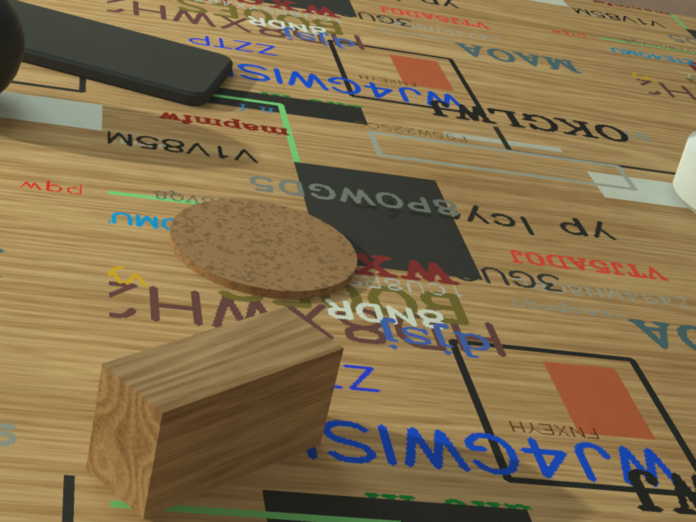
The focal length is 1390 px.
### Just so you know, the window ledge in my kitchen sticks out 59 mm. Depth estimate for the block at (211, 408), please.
~450 mm

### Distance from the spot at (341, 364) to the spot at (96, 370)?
~100 mm

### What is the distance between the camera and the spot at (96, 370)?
~521 mm

